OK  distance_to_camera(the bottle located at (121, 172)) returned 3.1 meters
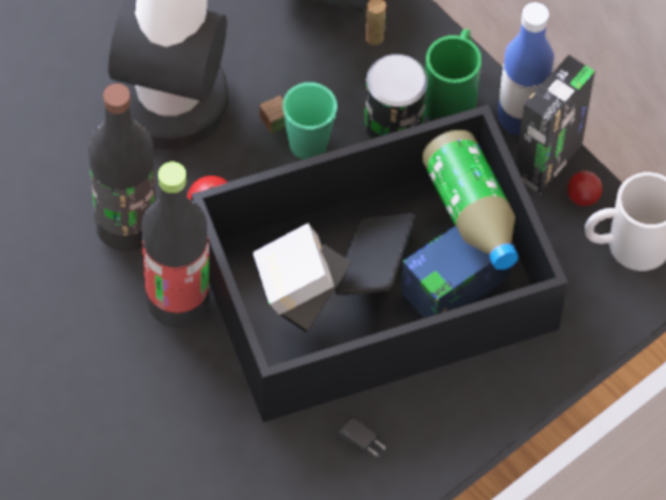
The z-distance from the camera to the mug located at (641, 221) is 3.3 meters.
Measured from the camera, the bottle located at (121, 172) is 3.1 meters away.
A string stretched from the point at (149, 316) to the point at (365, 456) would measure 0.3 meters.
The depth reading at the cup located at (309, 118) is 3.3 meters.
